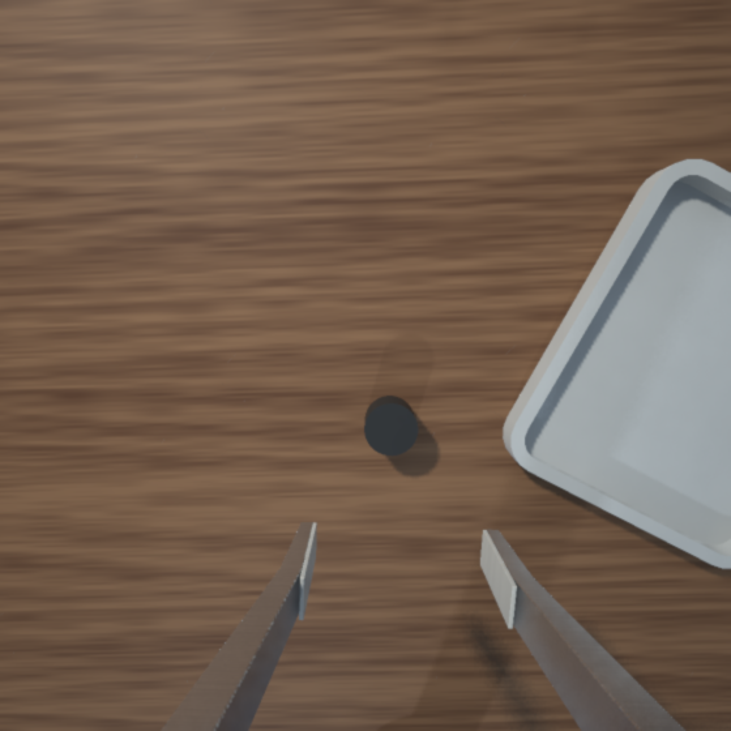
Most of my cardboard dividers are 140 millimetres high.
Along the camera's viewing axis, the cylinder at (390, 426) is 236 millimetres out.
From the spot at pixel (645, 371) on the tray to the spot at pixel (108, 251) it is 322 millimetres.
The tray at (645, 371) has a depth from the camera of 249 millimetres.
